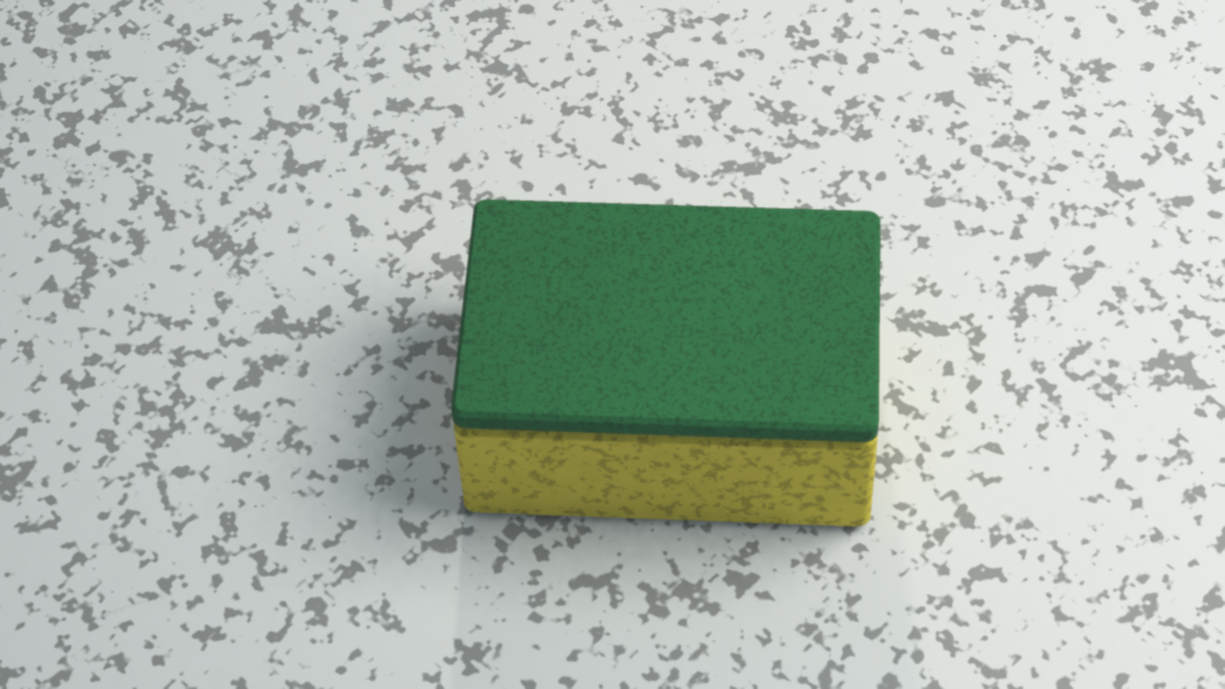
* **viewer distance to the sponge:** 58.1 centimeters
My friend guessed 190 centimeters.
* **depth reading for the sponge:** 58.1 centimeters
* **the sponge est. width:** 8.8 centimeters
